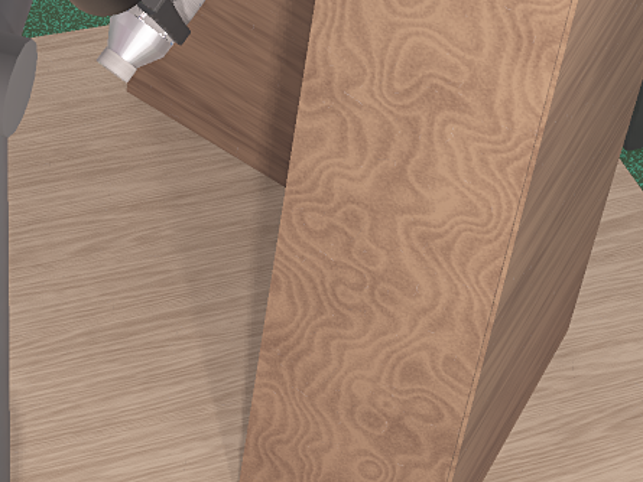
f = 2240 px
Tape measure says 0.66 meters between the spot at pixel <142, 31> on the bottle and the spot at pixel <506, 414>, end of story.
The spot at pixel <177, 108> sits 3.09 meters from the camera.
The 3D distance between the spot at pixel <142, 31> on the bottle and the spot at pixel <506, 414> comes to 0.66 meters.
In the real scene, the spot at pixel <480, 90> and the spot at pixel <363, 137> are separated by 0.15 meters, point to point.
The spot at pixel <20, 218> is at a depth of 2.94 meters.
